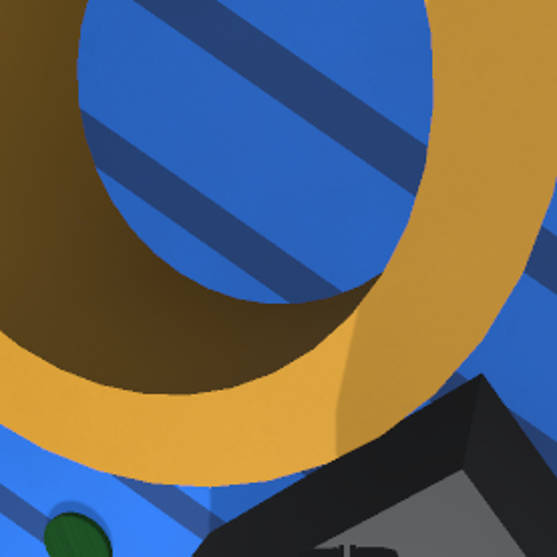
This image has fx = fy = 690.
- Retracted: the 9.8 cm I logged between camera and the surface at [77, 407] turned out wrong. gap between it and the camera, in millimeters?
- The surface at [77, 407] sits about 101 mm away.
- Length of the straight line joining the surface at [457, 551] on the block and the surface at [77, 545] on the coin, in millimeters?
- Close to 110 mm.
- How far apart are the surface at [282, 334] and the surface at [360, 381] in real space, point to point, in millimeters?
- About 31 mm apart.
